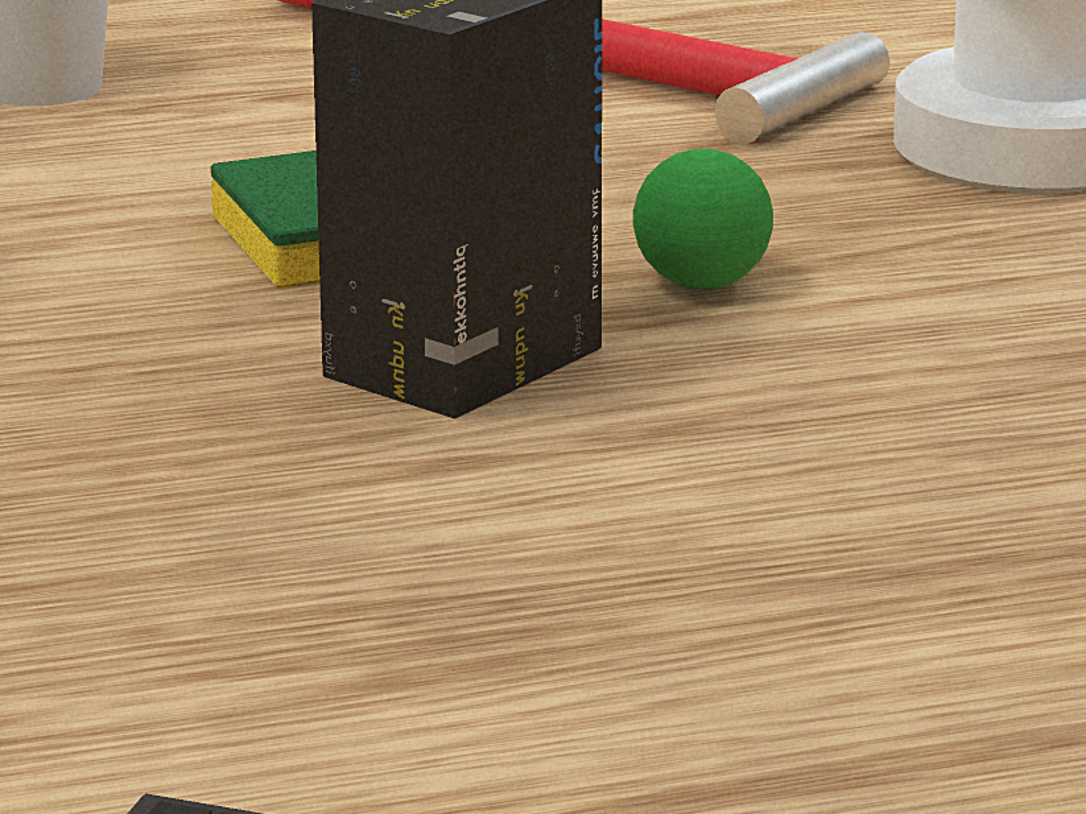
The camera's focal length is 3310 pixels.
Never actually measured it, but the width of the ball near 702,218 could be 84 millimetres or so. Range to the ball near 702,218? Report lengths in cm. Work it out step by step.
Real size ≈ 5.5 cm
Endpoints: (634, 218), (772, 218)
Apparent size = 772 − 634 = 138 px
Depth = focal length × real size ÷ apparent size = 3310 × 5.5 ÷ 138 = 131.9 cm
